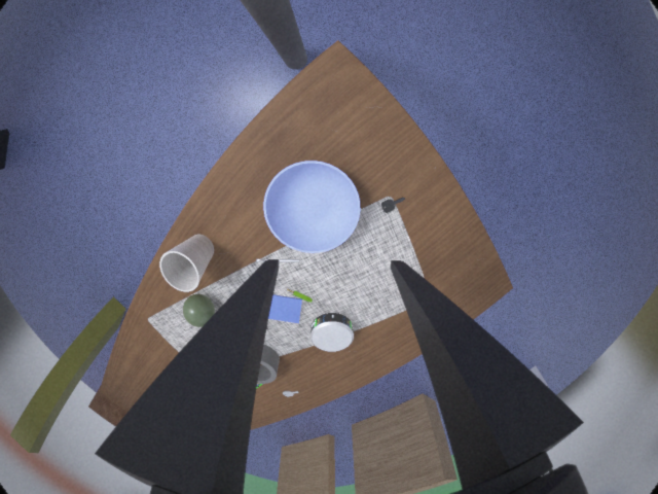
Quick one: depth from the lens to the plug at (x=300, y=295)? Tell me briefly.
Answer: Around 17.8 inches.
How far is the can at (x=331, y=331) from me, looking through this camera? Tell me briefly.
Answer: Looks like 18 inches.
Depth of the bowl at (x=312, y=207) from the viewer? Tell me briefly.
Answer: It's about 15.1 inches away.
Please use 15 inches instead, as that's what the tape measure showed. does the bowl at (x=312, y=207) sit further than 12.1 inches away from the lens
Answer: yes
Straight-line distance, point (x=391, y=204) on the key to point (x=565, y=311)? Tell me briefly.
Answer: I get 88.5 inches.
